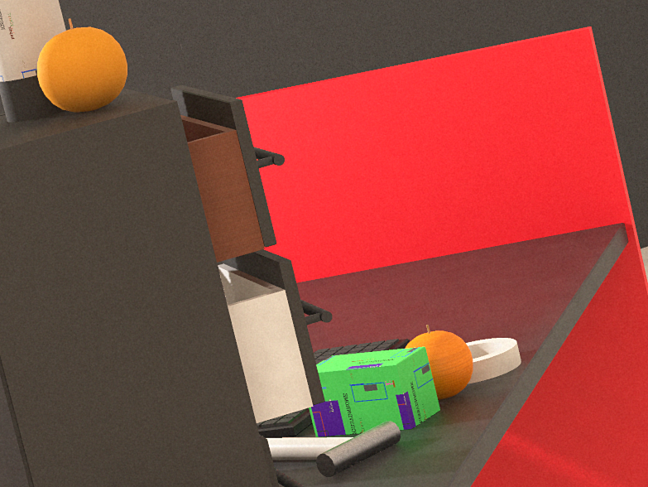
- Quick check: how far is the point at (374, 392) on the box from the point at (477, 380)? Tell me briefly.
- About 0.6 ft, straight-line.
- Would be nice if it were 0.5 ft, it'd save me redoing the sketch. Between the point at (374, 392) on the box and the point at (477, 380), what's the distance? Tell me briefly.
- Looks like 0.6 ft.
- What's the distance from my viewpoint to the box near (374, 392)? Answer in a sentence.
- It's 12.1 ft away.
